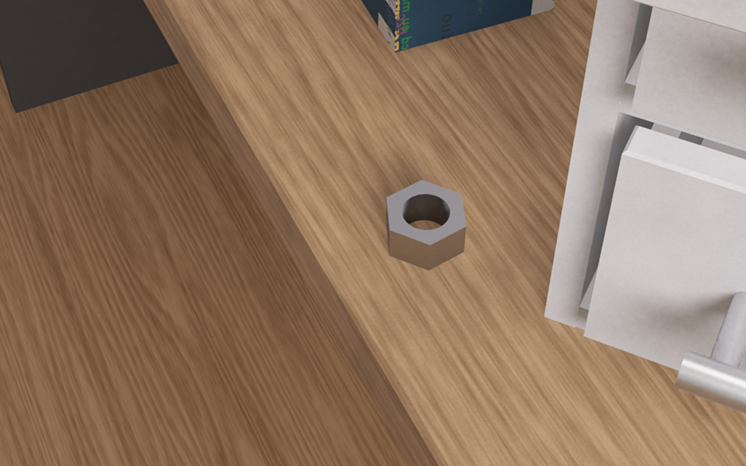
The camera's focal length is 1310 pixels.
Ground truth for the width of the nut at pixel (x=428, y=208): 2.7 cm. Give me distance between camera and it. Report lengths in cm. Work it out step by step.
True size = 2.7 cm (given)
Edge pixels: (386, 229), (465, 221)
Size in the image = sqrt((465 - 386)^2 + (229 - 221)^2) = 79 px
Distance from the camera = focal length * true size / size in the image = 1310 * 2.7 / 79 = 44.8 cm
